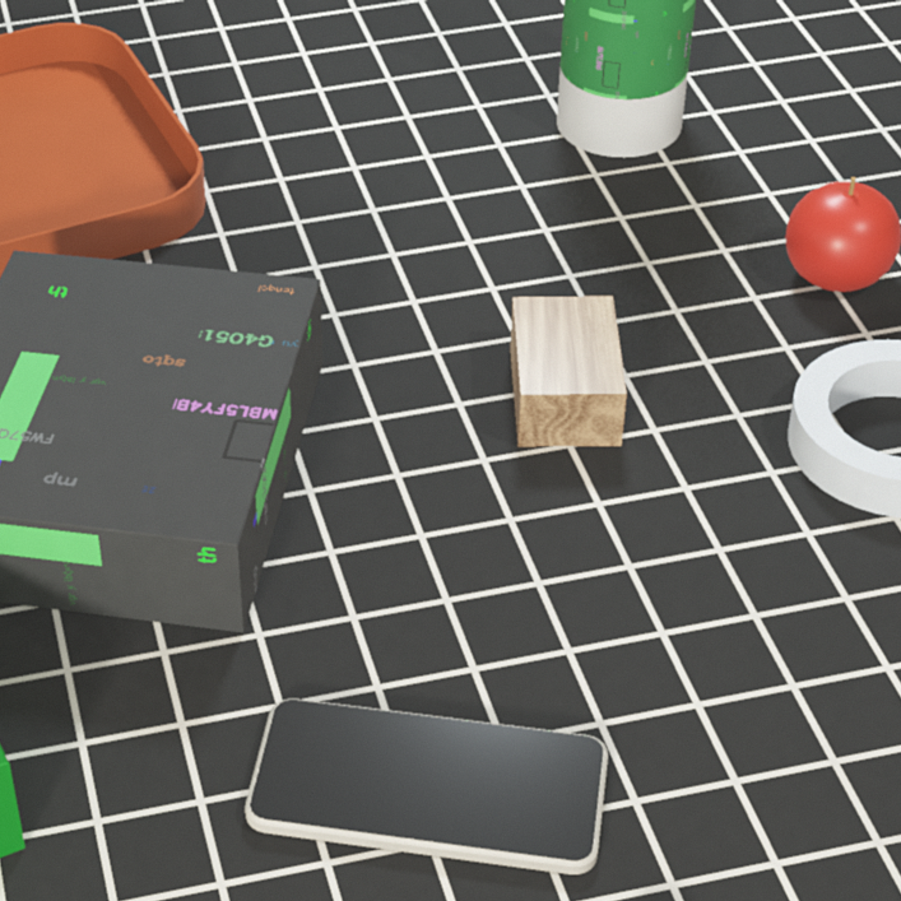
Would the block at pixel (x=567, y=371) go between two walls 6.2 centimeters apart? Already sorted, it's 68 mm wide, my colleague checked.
no
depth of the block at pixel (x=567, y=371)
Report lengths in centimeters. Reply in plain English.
Depth: 131.4 centimeters.
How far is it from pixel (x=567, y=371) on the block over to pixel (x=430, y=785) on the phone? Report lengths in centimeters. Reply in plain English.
I get 32 centimeters.
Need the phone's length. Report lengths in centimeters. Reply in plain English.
18.4 centimeters end to end.
